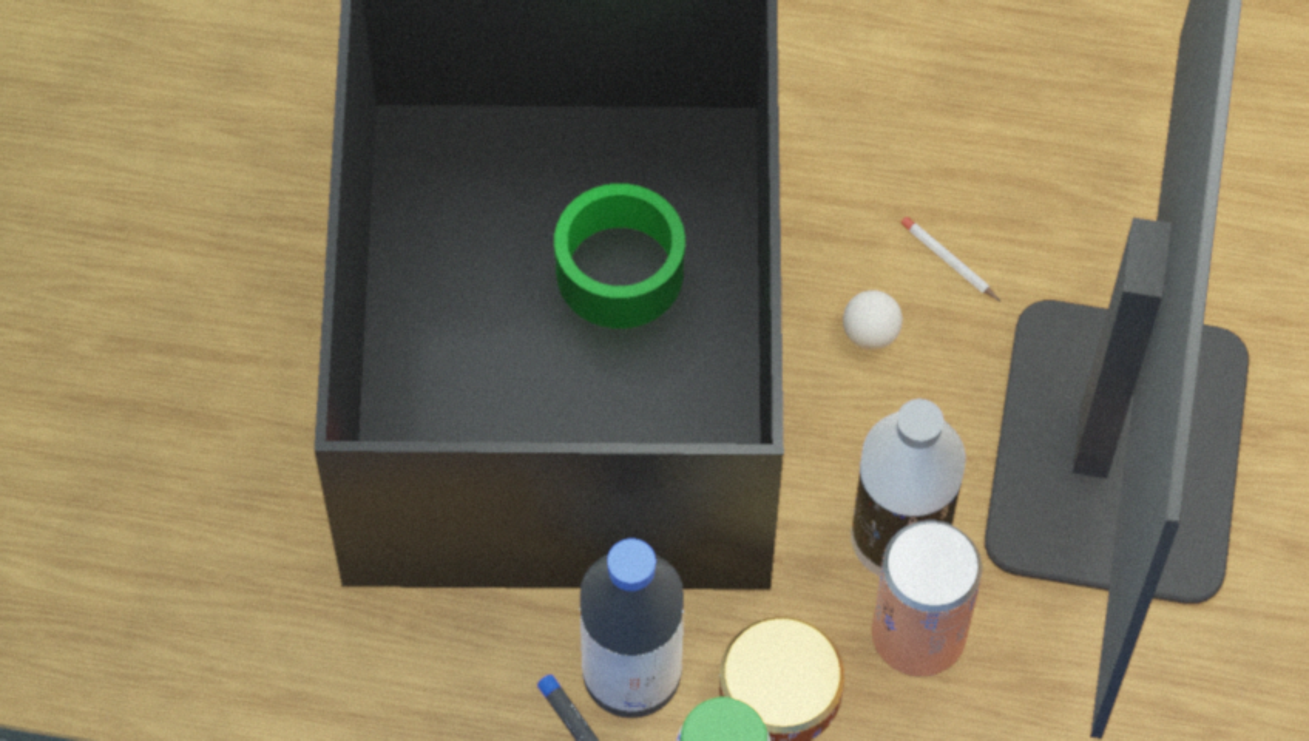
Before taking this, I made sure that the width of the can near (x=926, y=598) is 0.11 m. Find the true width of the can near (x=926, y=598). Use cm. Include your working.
True size = 11.0 cm (from the question)
Answer: 11.0 cm
